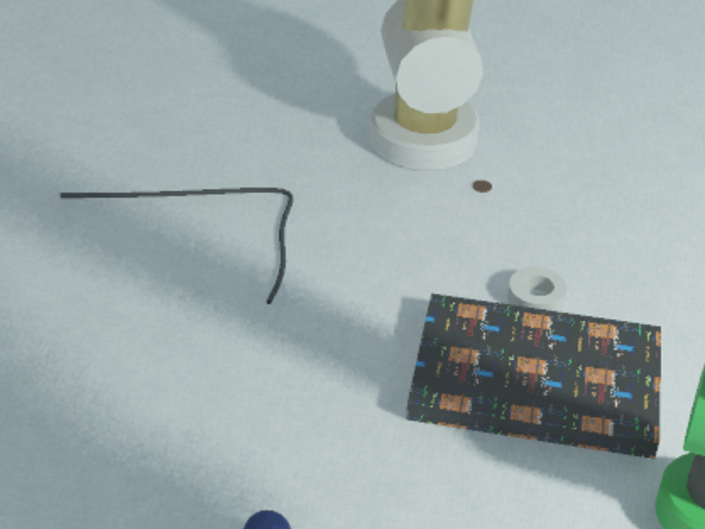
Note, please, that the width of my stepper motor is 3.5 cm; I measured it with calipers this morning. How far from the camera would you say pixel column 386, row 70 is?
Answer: Around 161.7 cm.
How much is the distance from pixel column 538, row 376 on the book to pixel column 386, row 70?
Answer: The distance is about 57.9 cm.
